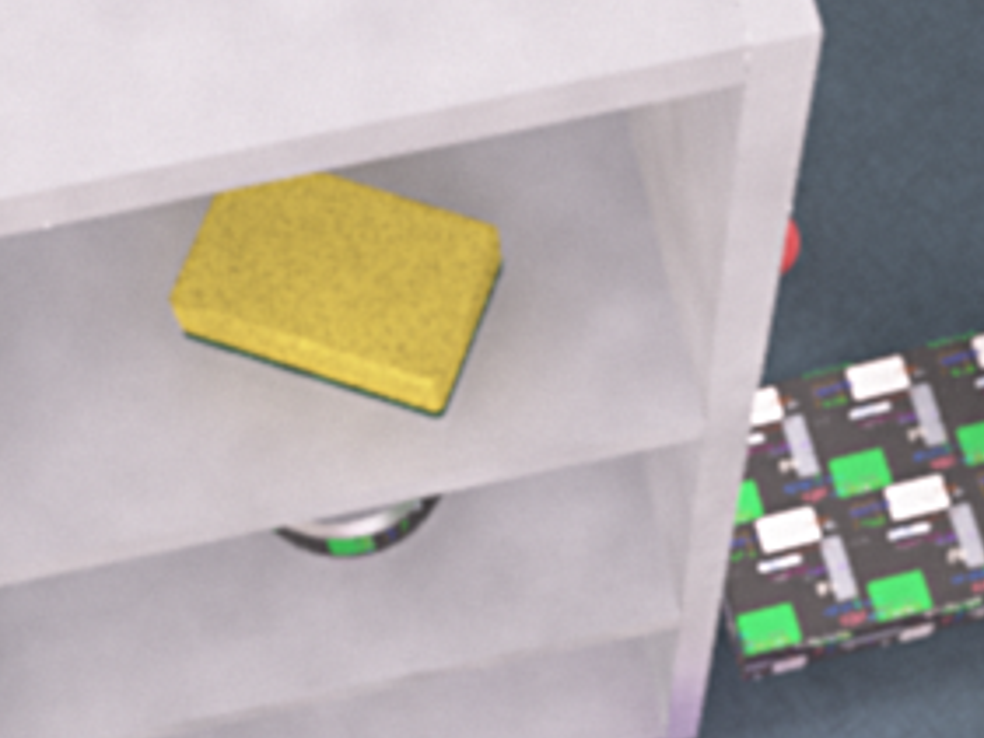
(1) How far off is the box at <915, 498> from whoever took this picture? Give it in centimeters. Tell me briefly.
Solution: Maybe 108.8 centimetres.
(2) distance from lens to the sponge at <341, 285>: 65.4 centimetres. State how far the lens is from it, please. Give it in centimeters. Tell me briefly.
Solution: 65.4 centimetres from the camera.
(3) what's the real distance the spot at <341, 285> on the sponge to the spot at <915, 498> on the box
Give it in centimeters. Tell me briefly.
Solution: I get 50.4 centimetres.
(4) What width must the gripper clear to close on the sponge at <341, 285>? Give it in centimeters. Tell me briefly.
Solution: 6.2 centimetres
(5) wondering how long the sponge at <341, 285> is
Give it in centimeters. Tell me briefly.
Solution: 9.1 centimetres.
